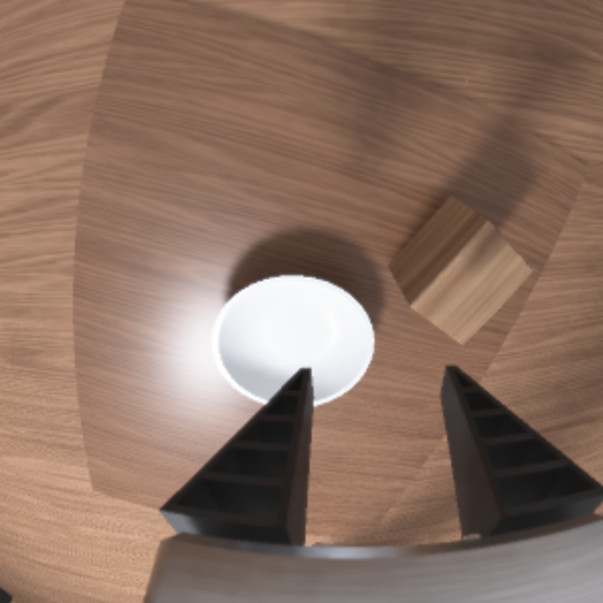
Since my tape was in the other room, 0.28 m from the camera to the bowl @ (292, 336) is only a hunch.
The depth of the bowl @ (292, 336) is 0.239 m.
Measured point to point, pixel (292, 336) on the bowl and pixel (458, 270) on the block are 0.109 m apart.
